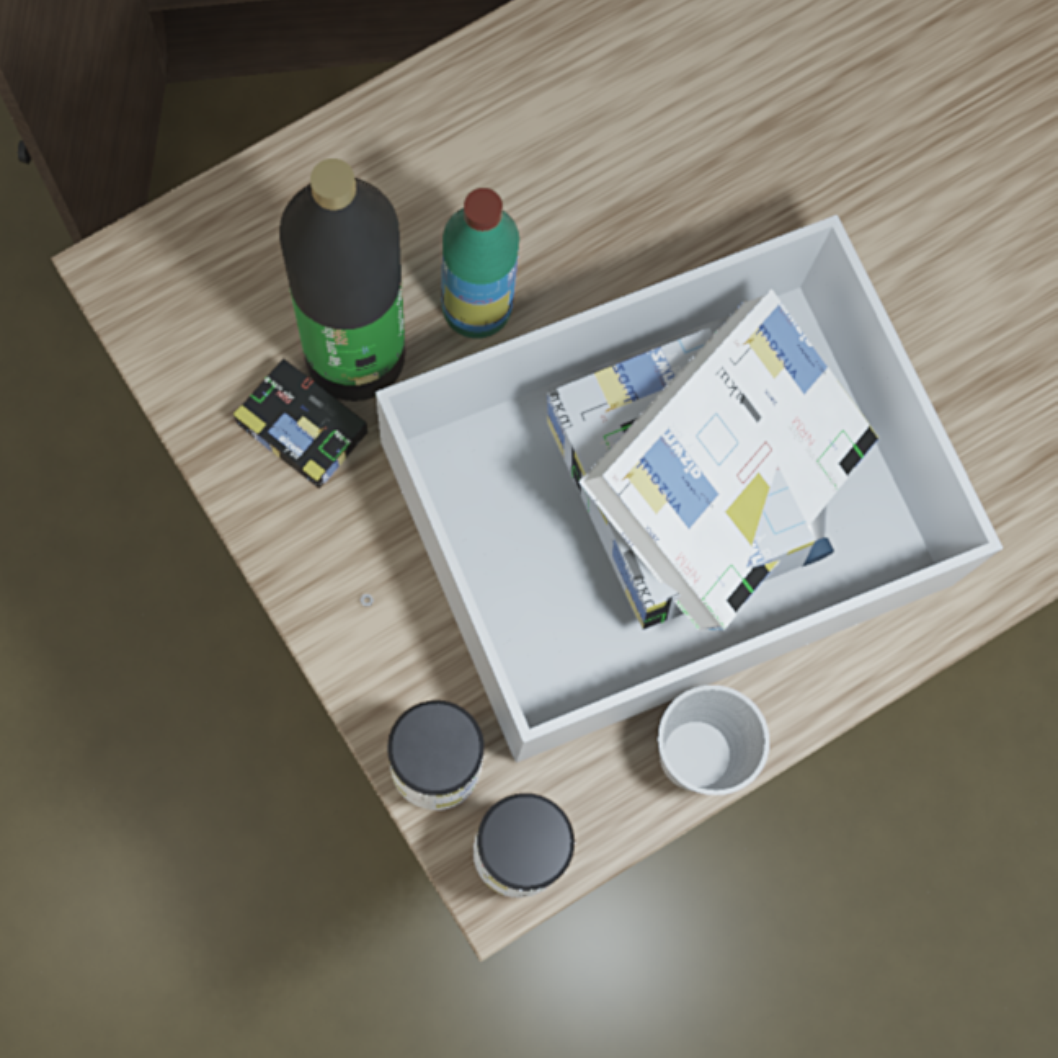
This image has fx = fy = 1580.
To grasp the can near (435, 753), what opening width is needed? roughly 70 millimeters
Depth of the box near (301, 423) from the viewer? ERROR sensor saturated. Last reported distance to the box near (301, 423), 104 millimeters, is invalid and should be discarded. 1340 millimeters or so.
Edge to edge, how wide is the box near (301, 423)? I'd say 98 millimeters.
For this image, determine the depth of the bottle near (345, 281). Around 1141 millimeters.
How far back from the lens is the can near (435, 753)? It's about 1200 millimeters away.
